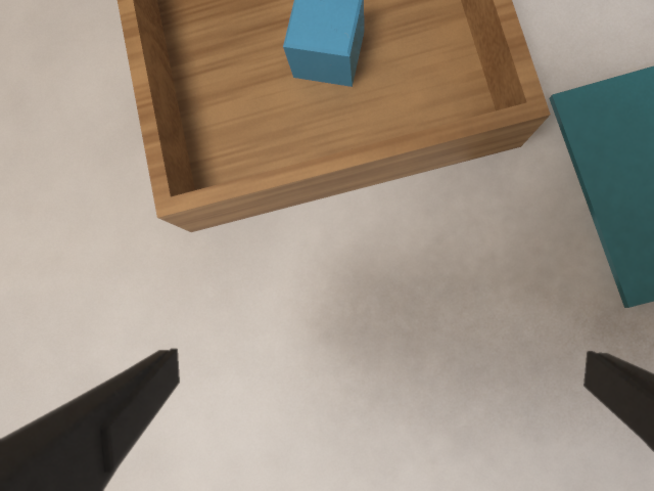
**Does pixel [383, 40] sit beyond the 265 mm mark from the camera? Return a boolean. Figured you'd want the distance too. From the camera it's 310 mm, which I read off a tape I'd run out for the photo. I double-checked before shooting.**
true

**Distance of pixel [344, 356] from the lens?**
288 mm.

